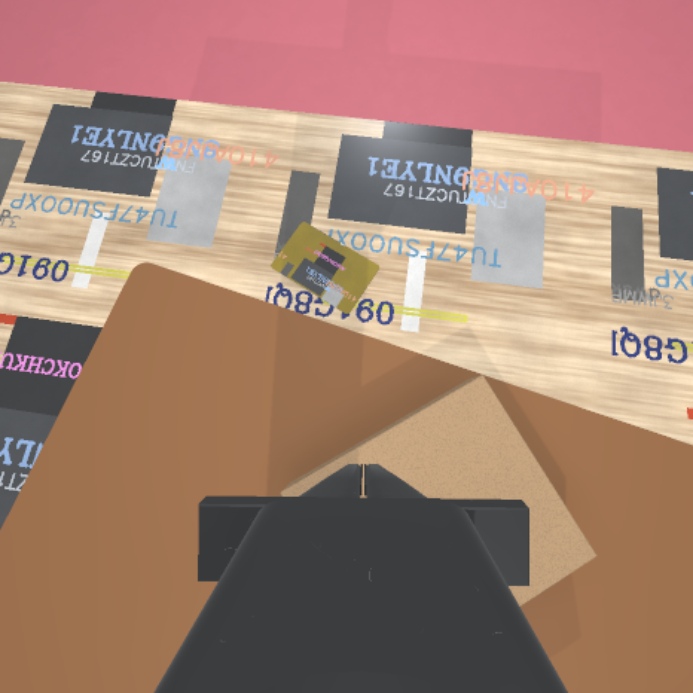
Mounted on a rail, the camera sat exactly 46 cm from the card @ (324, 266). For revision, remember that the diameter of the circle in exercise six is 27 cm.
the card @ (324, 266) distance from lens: 46 cm
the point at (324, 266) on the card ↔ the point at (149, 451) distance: 29 cm
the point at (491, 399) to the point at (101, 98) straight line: 65 cm
